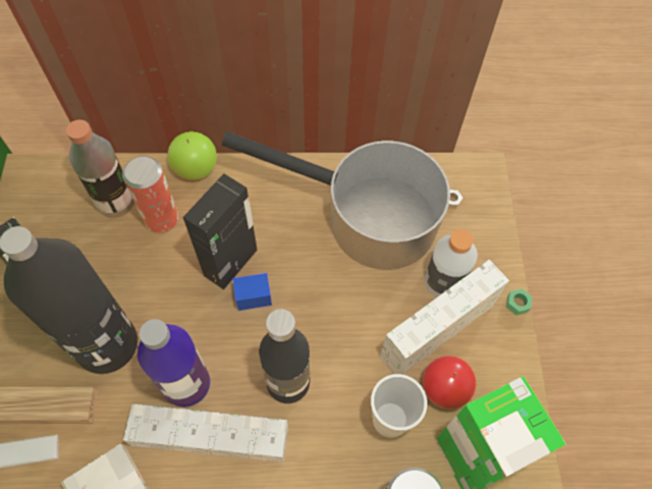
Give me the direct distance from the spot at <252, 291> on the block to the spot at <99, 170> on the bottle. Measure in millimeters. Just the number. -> 269
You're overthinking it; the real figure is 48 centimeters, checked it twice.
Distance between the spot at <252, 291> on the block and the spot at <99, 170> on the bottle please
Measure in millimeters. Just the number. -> 480
